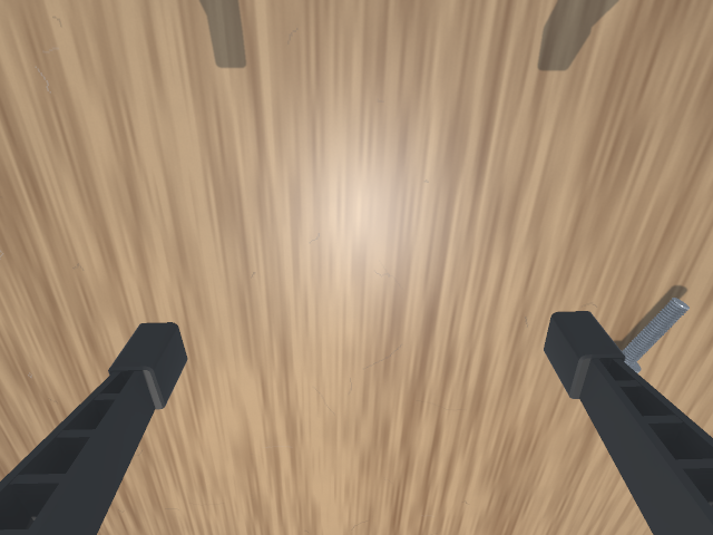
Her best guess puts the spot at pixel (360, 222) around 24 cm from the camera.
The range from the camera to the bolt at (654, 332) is 20.6 cm.
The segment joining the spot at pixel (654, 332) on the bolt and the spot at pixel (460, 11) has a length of 16.4 cm.
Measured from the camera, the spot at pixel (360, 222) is 19.8 cm away.
